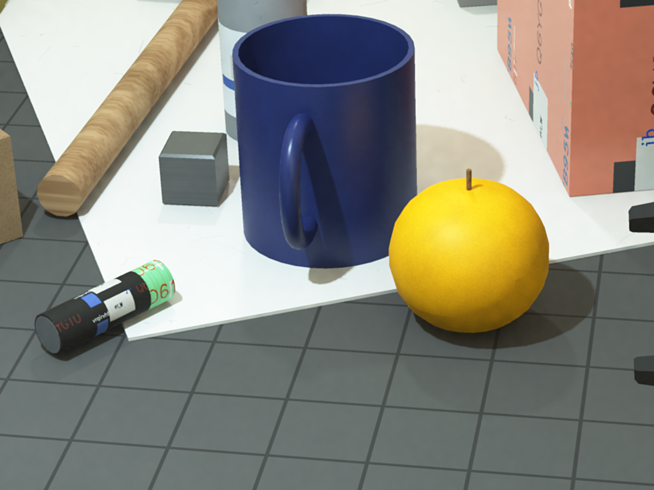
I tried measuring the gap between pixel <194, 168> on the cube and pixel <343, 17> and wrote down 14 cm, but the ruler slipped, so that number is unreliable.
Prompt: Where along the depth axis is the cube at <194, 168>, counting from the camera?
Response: approximately 105.5 cm

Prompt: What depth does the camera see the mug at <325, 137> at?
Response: approximately 96.8 cm

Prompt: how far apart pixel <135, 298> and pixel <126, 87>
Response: approximately 22 cm

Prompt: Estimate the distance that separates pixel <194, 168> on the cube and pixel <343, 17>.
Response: approximately 11.3 cm

